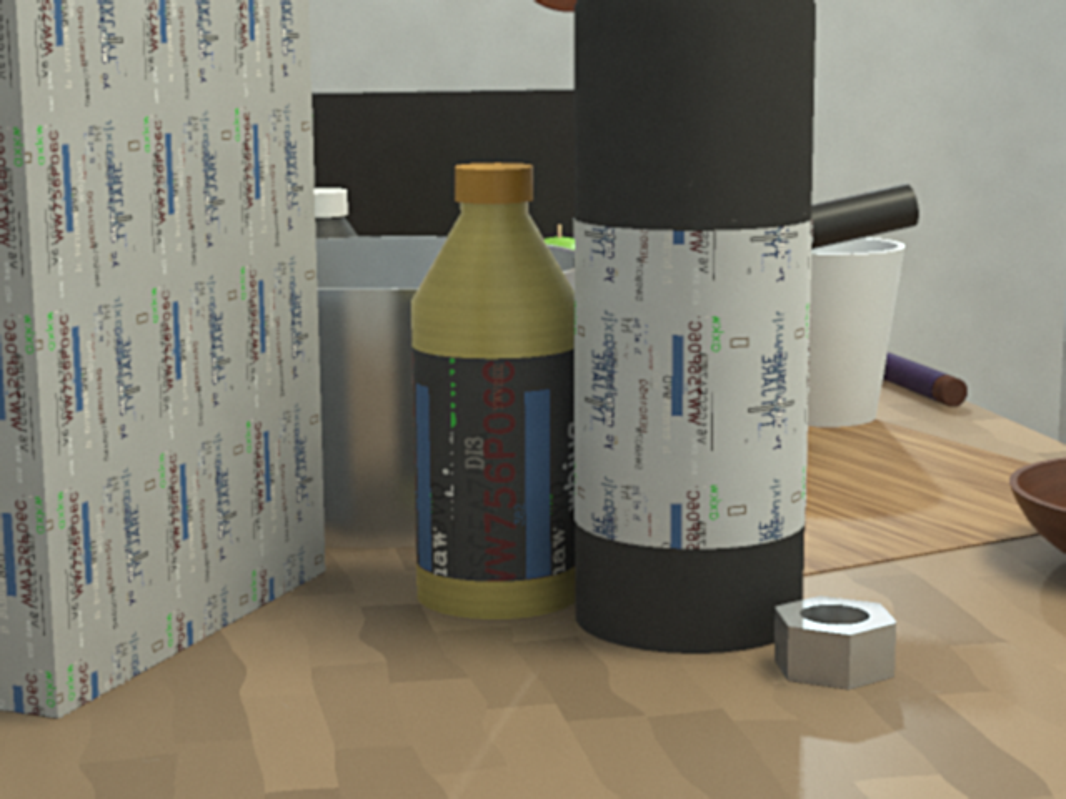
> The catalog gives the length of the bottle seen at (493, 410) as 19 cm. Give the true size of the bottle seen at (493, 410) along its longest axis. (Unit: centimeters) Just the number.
19
